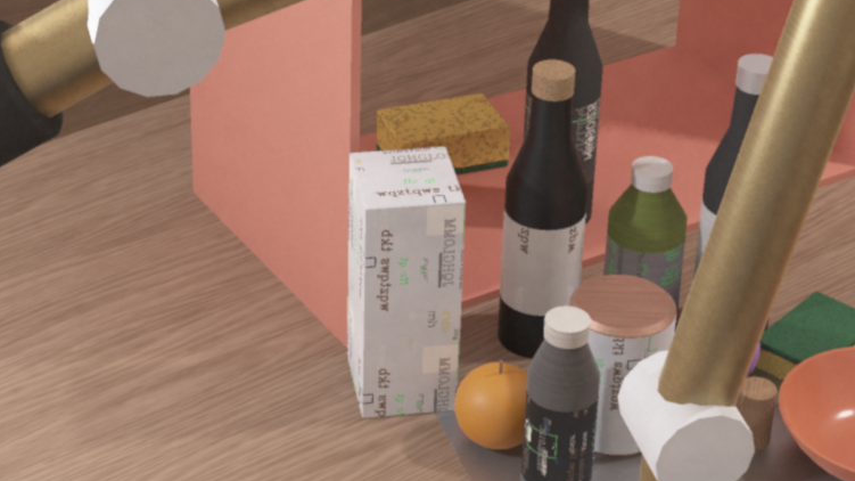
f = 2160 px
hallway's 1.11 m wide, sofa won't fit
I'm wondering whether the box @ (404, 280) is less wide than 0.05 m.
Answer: No
